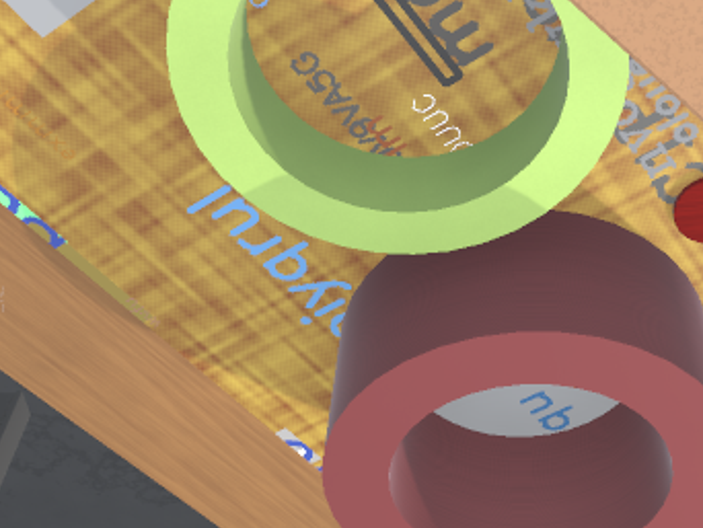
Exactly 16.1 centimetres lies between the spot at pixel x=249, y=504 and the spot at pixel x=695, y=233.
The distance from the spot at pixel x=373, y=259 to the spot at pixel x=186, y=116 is 6.6 centimetres.
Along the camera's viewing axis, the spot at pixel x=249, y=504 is 32.5 centimetres out.
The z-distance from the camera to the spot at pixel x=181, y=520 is 124.3 centimetres.
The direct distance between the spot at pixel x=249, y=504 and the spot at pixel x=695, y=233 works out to 16.1 centimetres.
